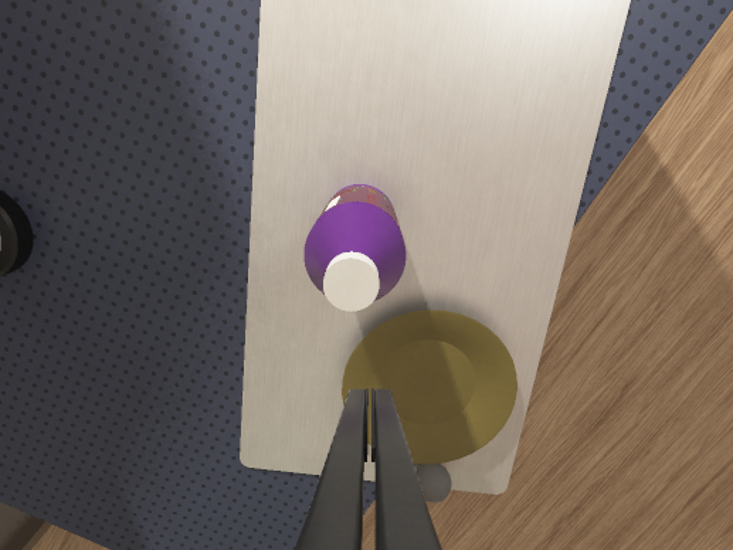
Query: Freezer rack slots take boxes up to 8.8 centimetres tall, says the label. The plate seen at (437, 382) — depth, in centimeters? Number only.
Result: 46.2
